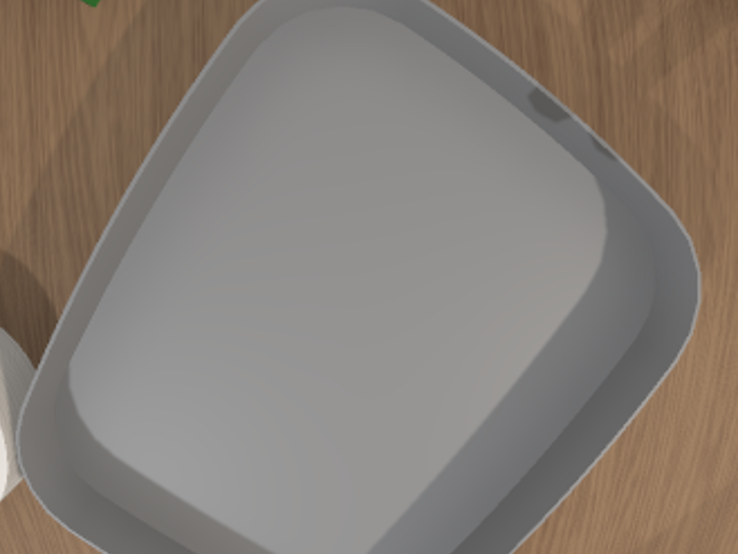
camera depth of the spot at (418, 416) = 27.2 centimeters
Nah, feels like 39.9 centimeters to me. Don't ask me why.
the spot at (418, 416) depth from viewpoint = 27.2 centimeters
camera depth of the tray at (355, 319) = 26.3 centimeters
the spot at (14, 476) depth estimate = 23.1 centimeters
